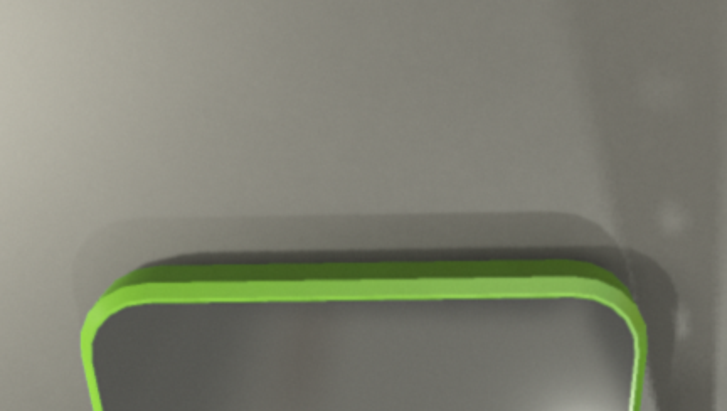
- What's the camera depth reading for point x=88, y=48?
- 100 mm
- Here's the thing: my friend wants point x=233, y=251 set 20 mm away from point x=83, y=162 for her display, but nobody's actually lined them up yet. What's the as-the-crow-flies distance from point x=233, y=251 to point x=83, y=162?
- 22 mm
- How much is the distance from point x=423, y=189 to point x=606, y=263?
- 27 mm
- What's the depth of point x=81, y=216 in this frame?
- 109 mm
